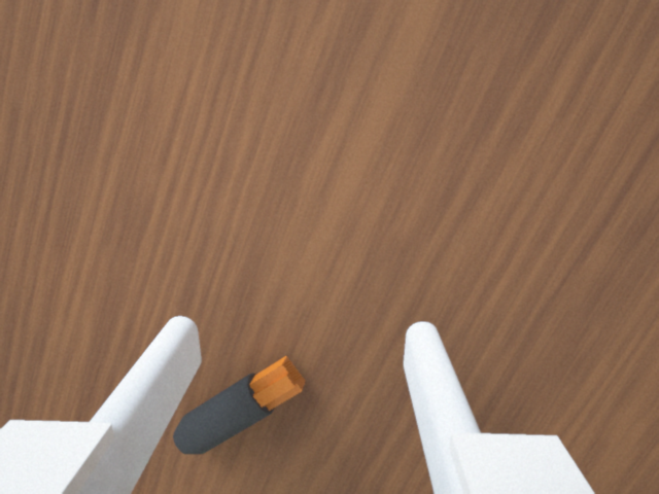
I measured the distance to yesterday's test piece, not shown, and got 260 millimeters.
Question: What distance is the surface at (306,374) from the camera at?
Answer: 144 millimeters

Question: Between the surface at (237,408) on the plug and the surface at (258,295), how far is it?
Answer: 39 millimeters

